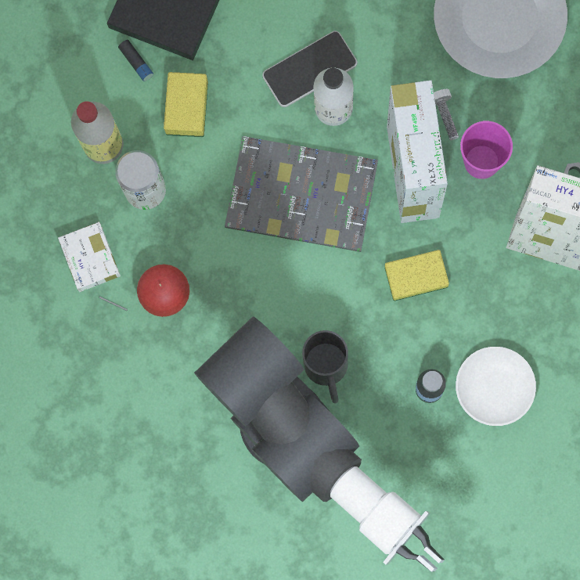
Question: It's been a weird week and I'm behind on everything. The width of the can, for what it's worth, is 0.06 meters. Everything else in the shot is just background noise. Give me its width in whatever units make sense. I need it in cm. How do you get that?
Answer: Physical size ≈ 6.0 cm (as stated)
So the width is 6.0 cm.
